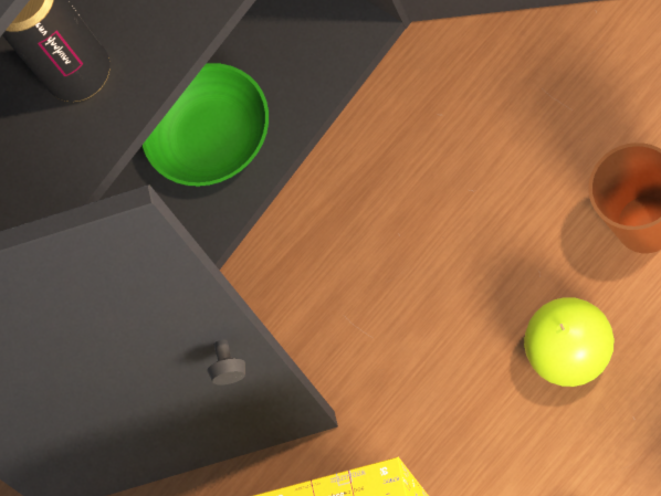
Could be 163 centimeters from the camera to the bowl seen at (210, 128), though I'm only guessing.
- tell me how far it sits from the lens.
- about 204 centimeters
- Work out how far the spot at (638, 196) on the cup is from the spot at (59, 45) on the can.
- about 51 centimeters
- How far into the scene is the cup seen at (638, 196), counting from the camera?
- about 194 centimeters
